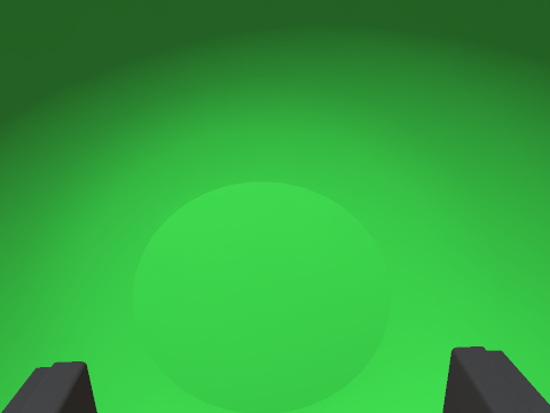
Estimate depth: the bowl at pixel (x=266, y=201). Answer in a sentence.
The depth of the bowl at pixel (x=266, y=201) is 120 millimetres.

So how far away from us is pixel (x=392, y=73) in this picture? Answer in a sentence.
The range from the camera to pixel (x=392, y=73) is 94 millimetres.

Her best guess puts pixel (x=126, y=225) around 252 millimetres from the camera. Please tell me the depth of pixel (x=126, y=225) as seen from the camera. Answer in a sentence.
The z-distance from the camera to pixel (x=126, y=225) is 119 millimetres.

